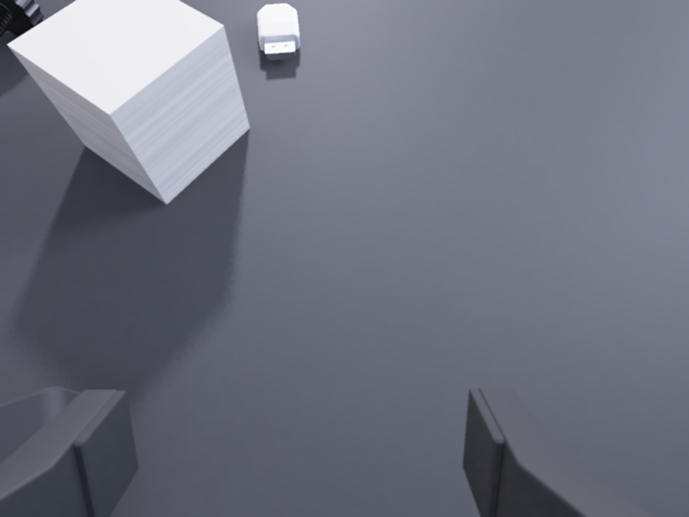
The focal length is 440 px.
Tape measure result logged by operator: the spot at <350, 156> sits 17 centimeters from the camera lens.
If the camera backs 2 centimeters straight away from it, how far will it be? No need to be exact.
Going by the figure you gave, it's 19 centimeters.

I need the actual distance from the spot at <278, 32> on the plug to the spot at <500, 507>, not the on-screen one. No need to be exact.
19 centimeters

